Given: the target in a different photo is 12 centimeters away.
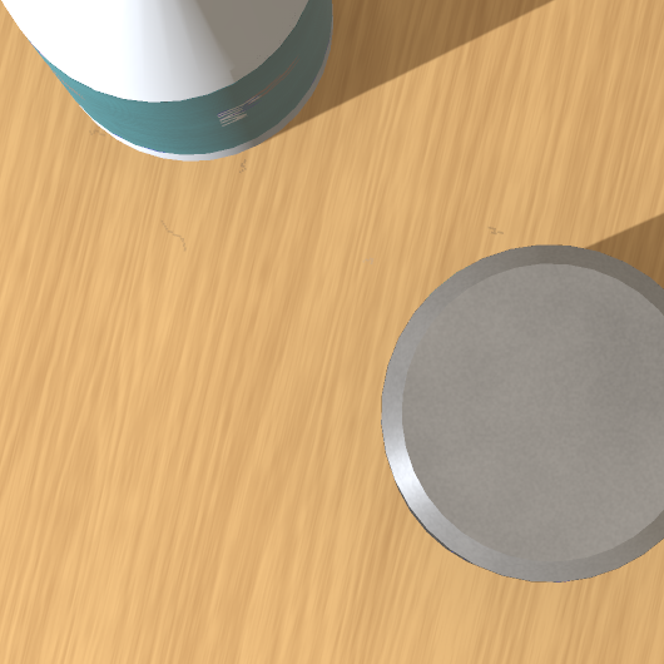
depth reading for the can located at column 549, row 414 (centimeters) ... 74
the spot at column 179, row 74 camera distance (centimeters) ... 72.8
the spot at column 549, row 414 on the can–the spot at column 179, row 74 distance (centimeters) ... 9.7
